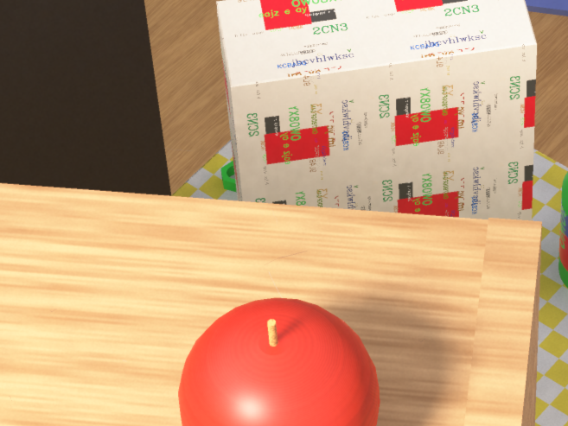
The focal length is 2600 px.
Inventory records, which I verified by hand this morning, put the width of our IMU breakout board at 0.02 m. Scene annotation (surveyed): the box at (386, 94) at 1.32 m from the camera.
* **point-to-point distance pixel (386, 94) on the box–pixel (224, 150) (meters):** 0.25
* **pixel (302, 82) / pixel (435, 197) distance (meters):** 0.12
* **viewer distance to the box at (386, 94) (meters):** 1.32
